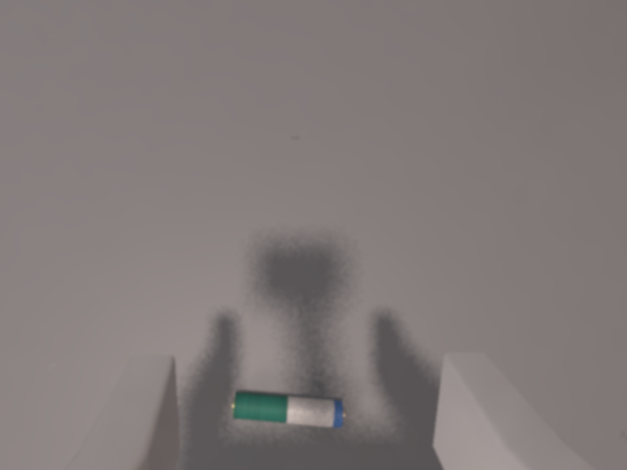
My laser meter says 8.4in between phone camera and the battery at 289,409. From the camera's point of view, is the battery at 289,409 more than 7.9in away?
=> yep
